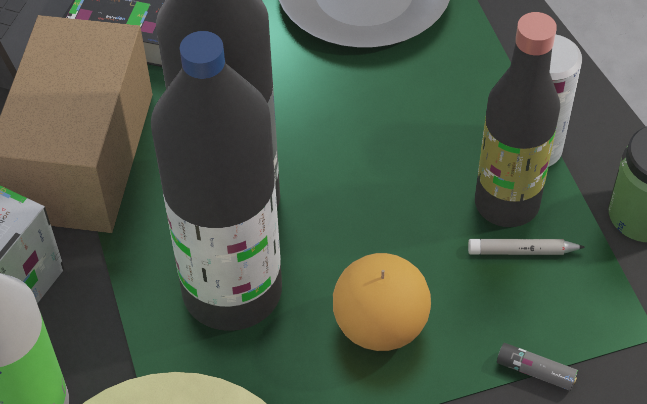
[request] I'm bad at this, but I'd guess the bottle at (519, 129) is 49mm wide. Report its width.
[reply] 59mm.
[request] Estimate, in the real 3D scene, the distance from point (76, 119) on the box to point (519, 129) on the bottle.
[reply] 380mm.
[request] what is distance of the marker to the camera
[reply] 1182mm.
